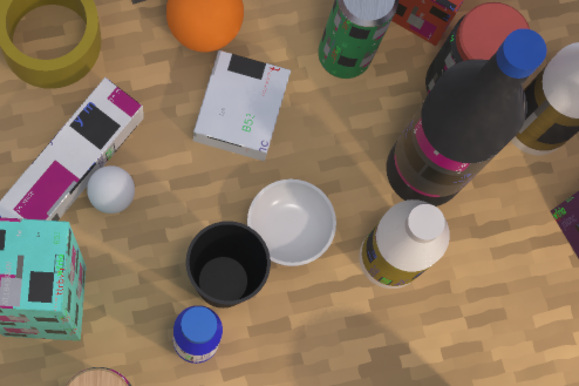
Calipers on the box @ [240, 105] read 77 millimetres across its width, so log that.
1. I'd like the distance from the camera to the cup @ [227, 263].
1136 millimetres.
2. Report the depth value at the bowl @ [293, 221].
1144 millimetres.
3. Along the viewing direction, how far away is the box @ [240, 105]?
1137 millimetres.
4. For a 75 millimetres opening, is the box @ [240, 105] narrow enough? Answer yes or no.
No.
